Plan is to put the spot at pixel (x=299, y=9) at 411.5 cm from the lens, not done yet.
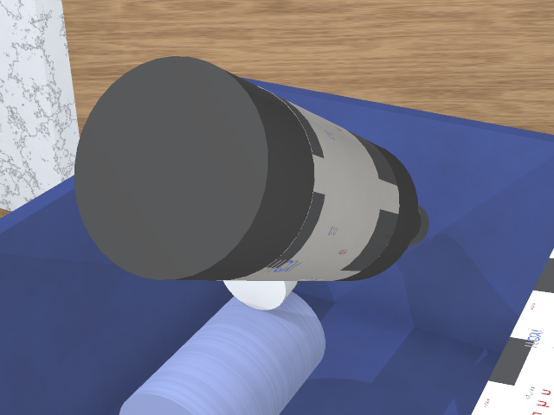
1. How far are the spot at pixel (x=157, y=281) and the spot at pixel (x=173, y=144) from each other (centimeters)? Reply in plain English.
A string stretched from the spot at pixel (x=157, y=281) to the spot at pixel (x=173, y=144) would measure 29.3 cm.
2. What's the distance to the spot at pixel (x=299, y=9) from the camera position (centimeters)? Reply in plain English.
The spot at pixel (x=299, y=9) sits 307.5 cm from the camera.
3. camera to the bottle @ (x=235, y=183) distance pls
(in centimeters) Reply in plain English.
The bottle @ (x=235, y=183) has a depth from the camera of 27.2 cm.
